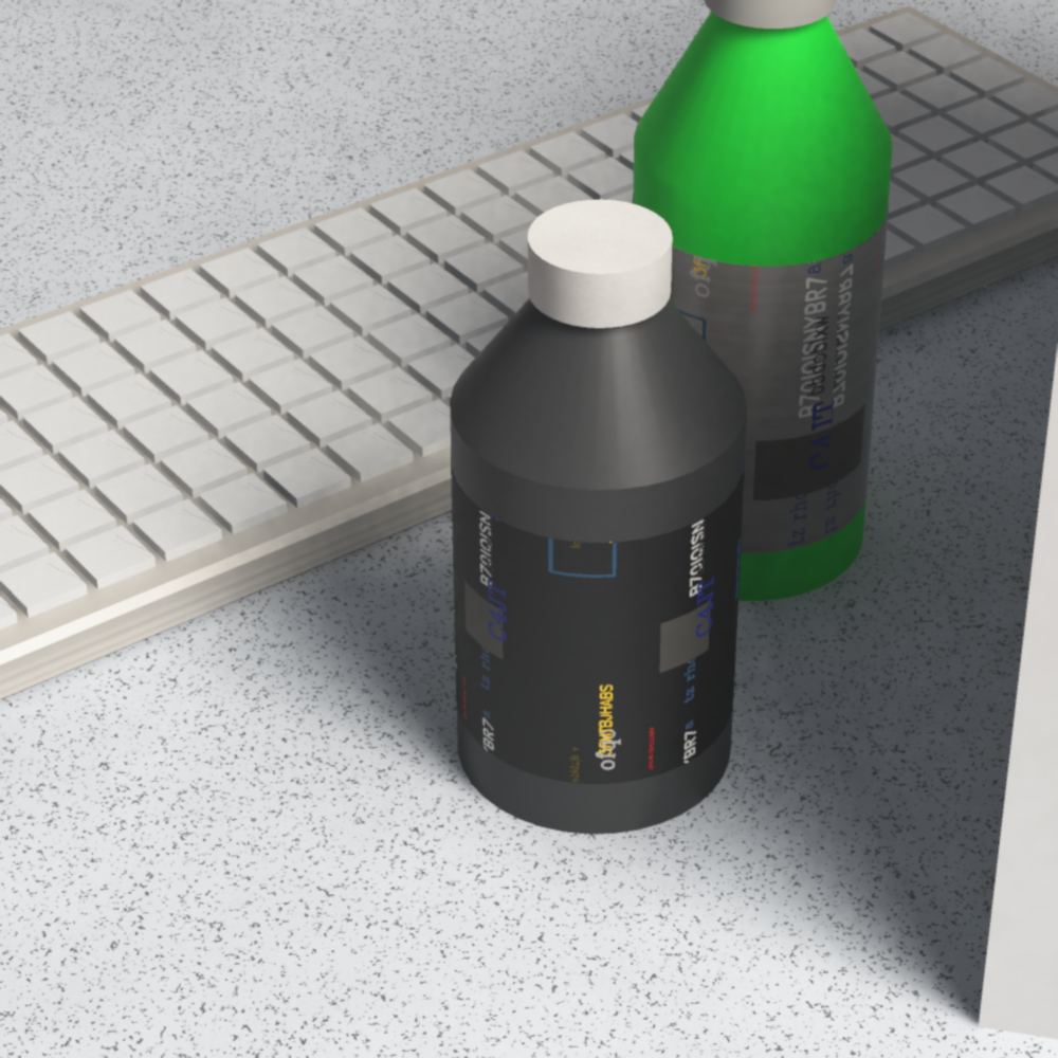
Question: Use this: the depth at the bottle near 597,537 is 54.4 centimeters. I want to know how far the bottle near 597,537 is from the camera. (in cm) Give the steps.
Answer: Distance from the camera = 54.4 cm (your figure)
There's nothing to calculate: the depth is 54.4 cm.
